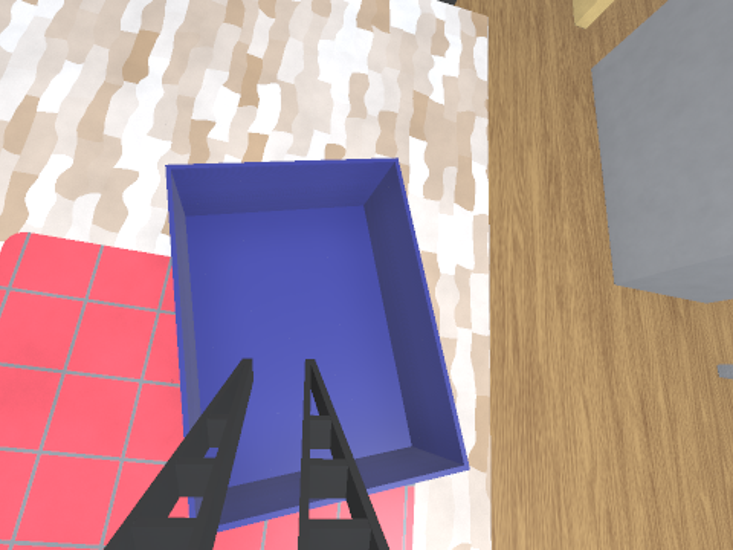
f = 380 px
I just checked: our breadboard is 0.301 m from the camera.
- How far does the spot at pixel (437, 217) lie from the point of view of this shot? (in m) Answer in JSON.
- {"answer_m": 0.349}
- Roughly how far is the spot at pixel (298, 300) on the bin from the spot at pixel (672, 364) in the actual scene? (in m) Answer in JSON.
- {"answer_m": 1.483}
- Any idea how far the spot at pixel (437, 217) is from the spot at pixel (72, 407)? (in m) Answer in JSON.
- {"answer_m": 0.309}
